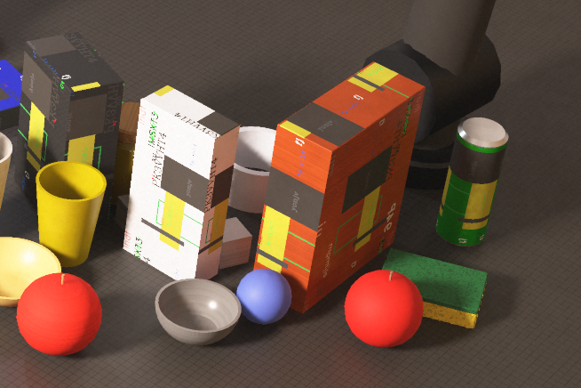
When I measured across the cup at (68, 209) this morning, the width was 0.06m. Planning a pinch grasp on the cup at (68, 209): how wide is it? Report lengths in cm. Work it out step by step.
True size = 6.0 cm (as stated)
No estimate is needed, so the answer is 6.0 cm.
